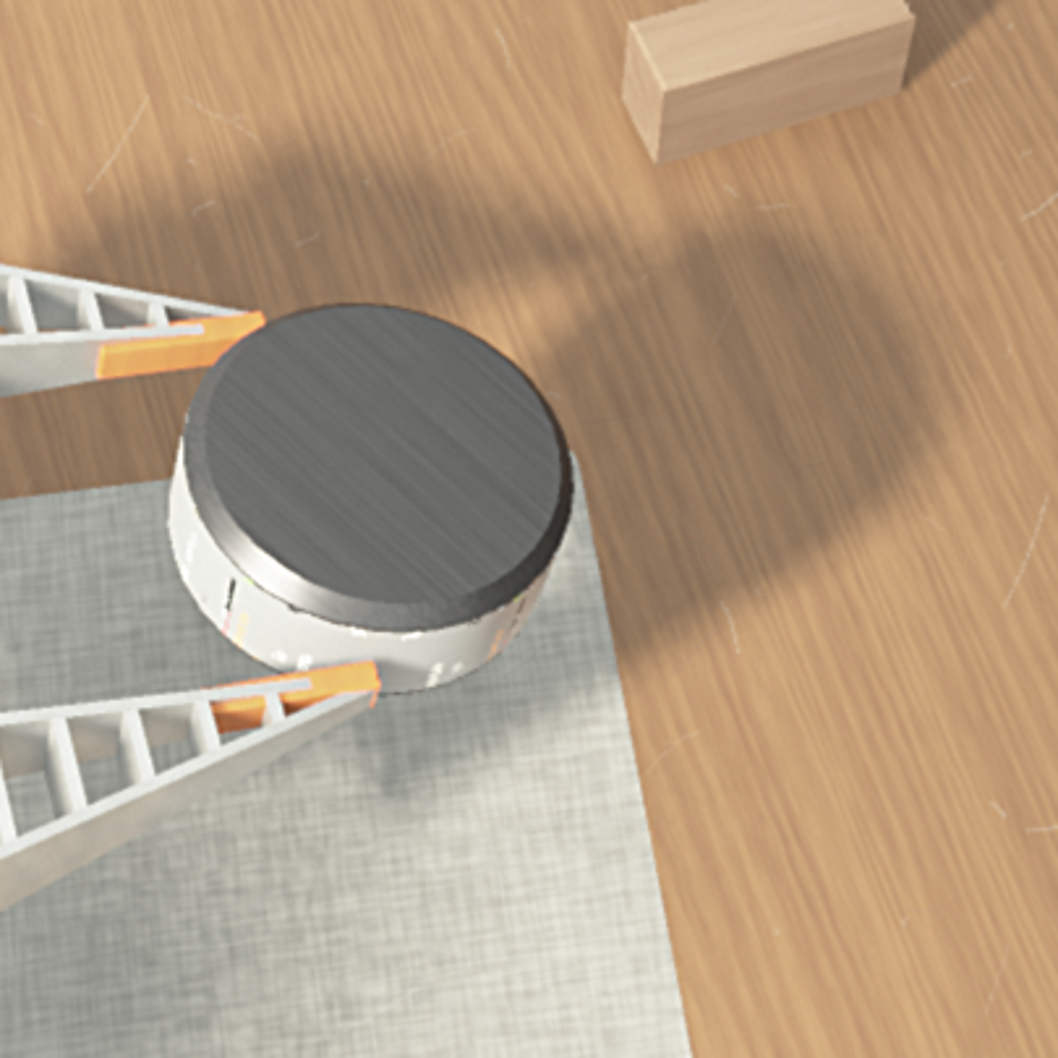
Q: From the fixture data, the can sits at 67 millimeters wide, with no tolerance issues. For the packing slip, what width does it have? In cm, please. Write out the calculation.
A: Real size = 6.7 cm (given)
Answer: 6.7 cm
